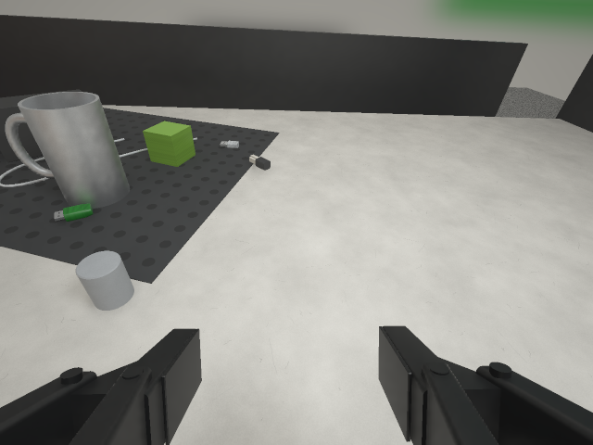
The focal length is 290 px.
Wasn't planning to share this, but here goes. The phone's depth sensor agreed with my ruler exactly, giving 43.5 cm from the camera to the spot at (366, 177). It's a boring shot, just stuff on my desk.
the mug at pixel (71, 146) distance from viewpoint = 29.5 cm
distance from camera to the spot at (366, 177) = 43.5 cm
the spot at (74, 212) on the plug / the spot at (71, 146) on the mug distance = 7 cm
